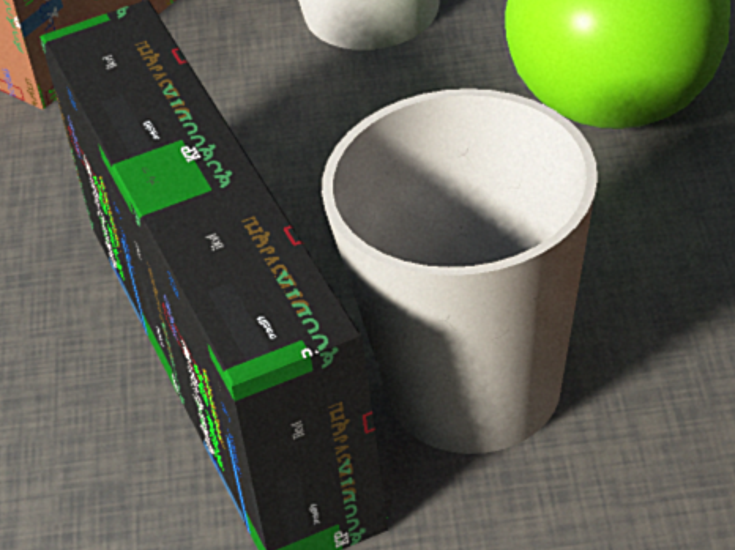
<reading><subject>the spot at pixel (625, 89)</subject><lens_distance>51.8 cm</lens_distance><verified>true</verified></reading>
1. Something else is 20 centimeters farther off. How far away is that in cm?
71.8 centimeters.
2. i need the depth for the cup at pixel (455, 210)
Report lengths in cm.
About 47.6 centimeters.
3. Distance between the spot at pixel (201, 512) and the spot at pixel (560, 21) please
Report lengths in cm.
About 16.7 centimeters.
